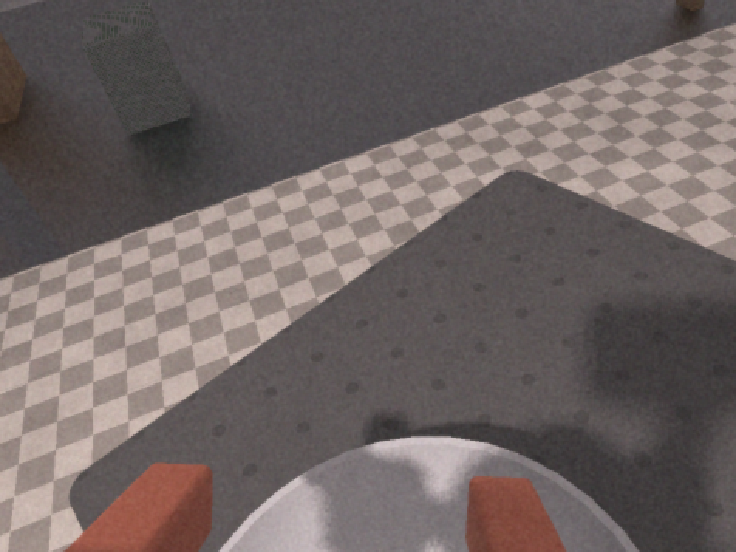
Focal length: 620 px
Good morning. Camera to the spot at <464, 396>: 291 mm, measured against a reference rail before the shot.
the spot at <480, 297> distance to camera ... 335 mm
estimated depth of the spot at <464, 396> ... 291 mm
